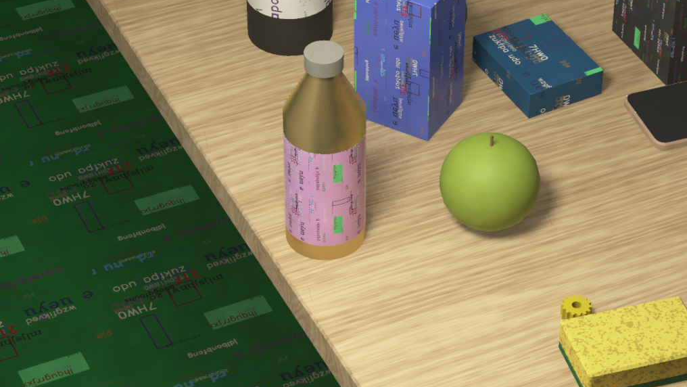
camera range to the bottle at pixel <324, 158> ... 5.7ft
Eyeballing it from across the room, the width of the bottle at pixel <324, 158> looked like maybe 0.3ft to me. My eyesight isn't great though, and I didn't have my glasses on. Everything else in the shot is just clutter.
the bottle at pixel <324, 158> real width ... 0.2ft
